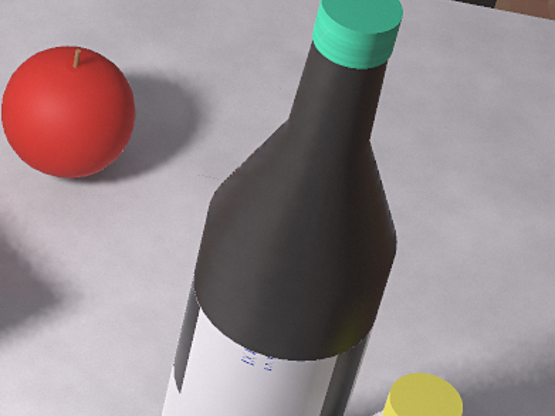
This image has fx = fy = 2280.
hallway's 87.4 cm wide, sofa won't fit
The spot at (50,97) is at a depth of 111.8 cm.
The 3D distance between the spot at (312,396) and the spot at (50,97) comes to 27 cm.
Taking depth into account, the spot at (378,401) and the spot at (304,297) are 23.1 cm apart.
